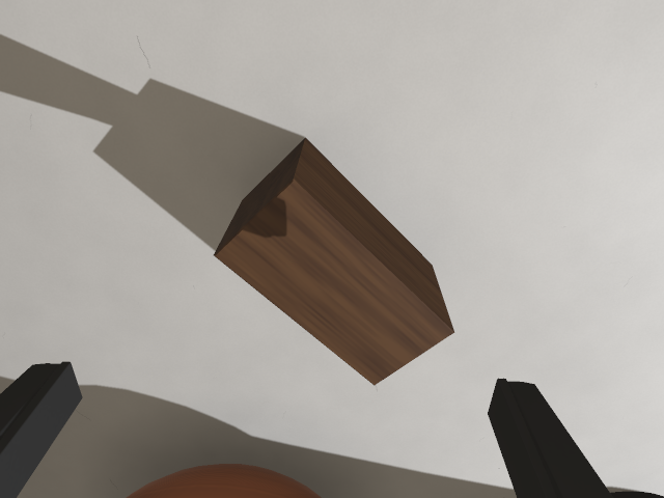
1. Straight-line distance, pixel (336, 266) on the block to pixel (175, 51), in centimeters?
Approx. 9.1 cm
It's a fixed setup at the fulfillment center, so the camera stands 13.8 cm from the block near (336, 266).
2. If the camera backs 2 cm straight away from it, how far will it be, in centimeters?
15.8 cm
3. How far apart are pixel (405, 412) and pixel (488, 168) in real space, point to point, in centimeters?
Approx. 13.2 cm
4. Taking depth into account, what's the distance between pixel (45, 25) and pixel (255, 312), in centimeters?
Approx. 13.1 cm
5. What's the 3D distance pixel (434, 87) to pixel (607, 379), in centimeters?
Approx. 16.6 cm
